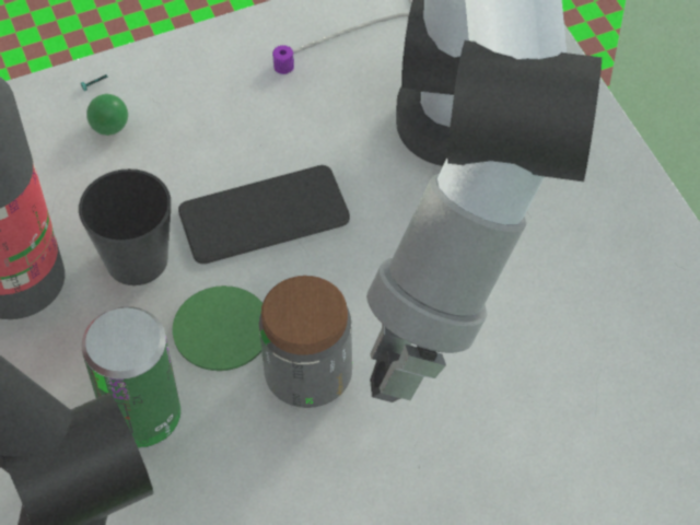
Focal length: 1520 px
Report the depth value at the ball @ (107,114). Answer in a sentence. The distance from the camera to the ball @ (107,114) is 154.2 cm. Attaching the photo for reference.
The camera is separated from the ball @ (107,114) by 154.2 cm.
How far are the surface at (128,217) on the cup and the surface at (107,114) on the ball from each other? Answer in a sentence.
The 3D distance between the surface at (128,217) on the cup and the surface at (107,114) on the ball comes to 12.9 cm.
